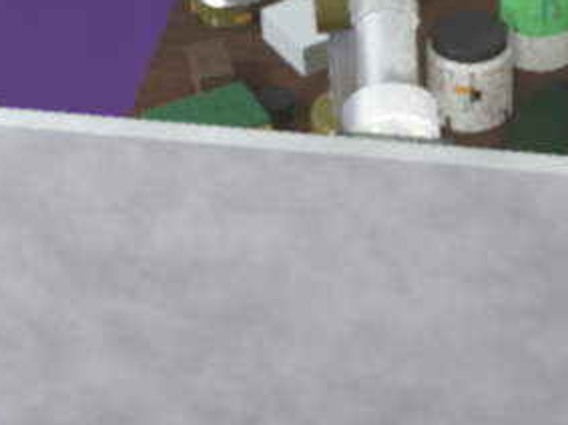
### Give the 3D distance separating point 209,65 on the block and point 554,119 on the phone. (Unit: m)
0.34m.

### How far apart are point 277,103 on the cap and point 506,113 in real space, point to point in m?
0.22m.

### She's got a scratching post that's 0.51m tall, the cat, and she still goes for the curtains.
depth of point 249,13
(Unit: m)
2.7m.

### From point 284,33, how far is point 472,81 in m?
0.23m.

